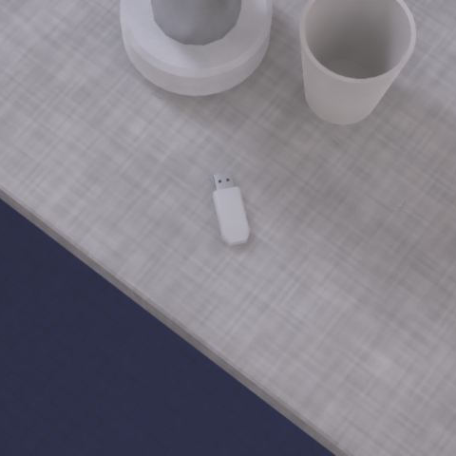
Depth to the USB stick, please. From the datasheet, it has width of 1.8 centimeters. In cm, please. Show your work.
True size = 1.8 cm (from the question)
Opposite edges: (217, 211), (244, 205)
Apparent size = √((244 − 217)² + (211 − 205)²) = 28 px
Focal length ≈ 1140 px
Depth = focal length × true size ÷ apparent size = 1140 × 1.8 ÷ 28 = 73.3 cm
